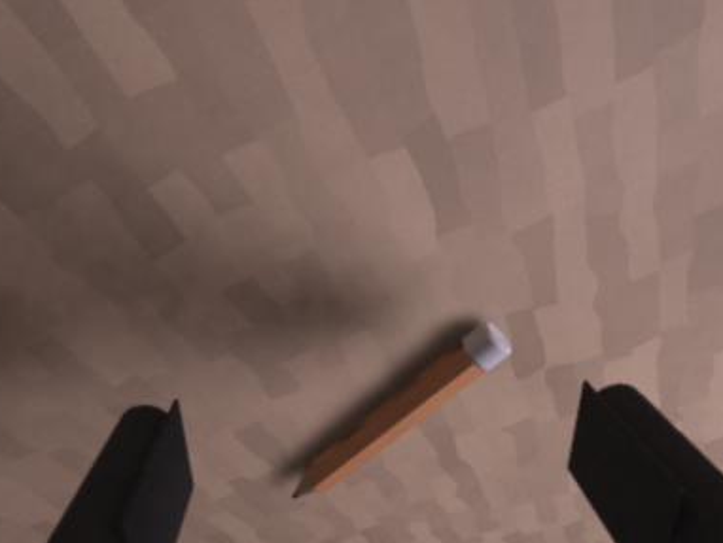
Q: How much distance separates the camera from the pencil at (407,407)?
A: 143 mm
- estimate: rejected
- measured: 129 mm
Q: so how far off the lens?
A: 129 mm
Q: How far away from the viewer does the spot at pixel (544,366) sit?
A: 140 mm
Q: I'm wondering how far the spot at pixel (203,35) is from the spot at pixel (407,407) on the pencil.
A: 99 mm
